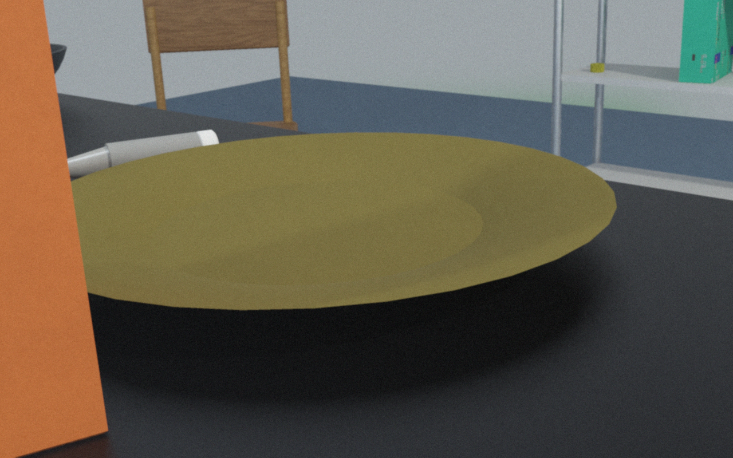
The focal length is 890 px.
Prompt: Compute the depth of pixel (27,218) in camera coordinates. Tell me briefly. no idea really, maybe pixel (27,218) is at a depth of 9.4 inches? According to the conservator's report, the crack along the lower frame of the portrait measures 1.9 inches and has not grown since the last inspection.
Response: Close to 7.1 inches.

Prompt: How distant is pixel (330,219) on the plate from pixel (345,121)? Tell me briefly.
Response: About 187.3 inches, straight-line.

